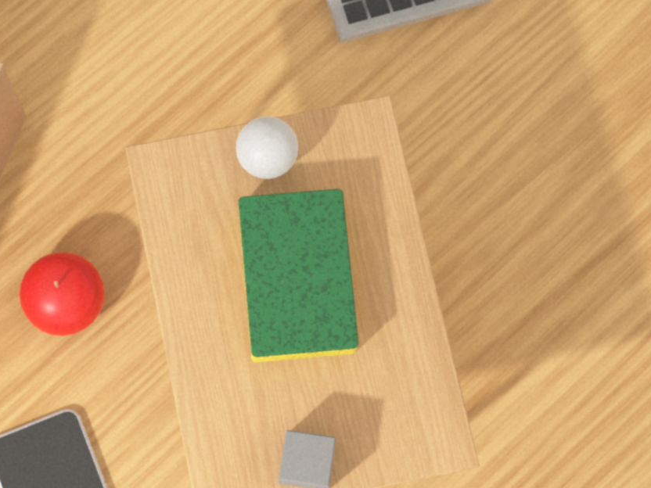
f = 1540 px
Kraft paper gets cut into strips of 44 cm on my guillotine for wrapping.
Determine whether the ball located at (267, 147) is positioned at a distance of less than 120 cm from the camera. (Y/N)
Y
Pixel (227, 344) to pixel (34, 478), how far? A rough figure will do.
21 cm
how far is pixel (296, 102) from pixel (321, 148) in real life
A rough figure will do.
16 cm
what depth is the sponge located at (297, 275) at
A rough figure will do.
103 cm
